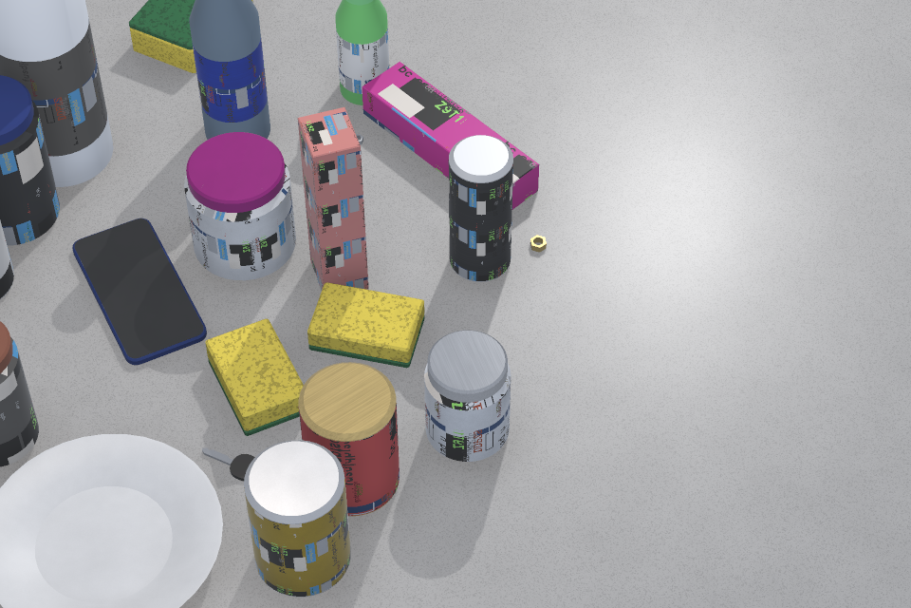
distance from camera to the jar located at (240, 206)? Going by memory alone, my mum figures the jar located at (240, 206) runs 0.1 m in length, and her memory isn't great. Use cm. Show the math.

Real size ≈ 12.5 cm
Edges: (230, 133), (251, 279)
Apparent size = √((251 - 230)² + (279 - 133)²) = 148 px
Focal length ≈ 2030 px
Depth = focal length · real size / apparent size = 2030 · 12.5 / 148 = 171.5 cm
